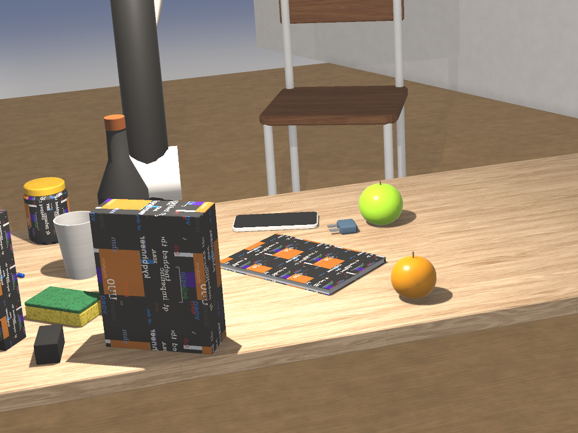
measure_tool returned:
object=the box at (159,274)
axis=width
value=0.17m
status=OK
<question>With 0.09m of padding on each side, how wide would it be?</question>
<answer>0.35m</answer>
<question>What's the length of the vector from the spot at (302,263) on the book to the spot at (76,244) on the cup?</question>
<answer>About 0.37m</answer>
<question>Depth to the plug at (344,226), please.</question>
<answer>About 1.92m</answer>
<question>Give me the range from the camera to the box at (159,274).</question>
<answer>About 1.49m</answer>
